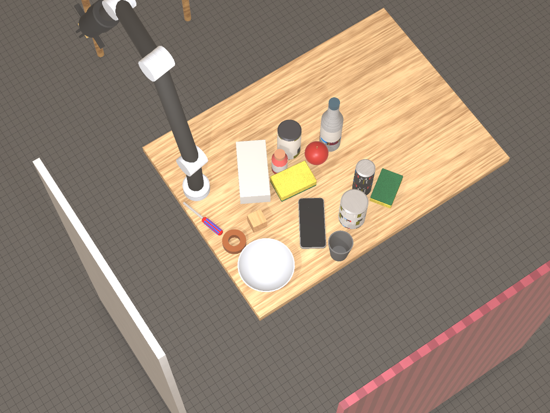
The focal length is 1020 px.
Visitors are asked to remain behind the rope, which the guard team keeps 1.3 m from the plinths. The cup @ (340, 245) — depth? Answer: 2.77 m
